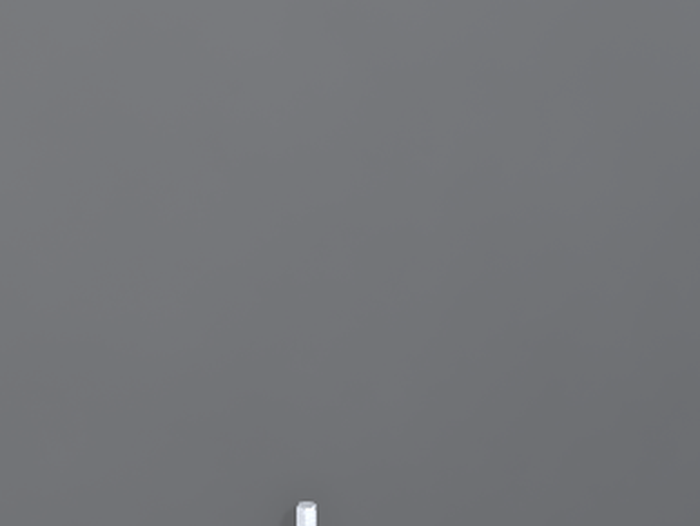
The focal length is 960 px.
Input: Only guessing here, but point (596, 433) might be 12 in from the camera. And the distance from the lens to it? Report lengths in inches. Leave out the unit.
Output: 14.4
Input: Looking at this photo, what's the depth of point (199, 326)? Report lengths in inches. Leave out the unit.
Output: 11.7
